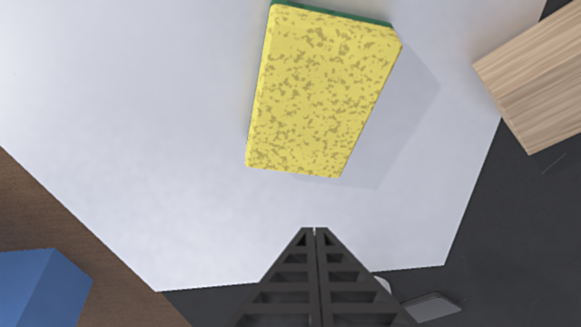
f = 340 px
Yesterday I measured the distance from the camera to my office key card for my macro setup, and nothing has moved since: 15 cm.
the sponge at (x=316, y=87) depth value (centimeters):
17.9
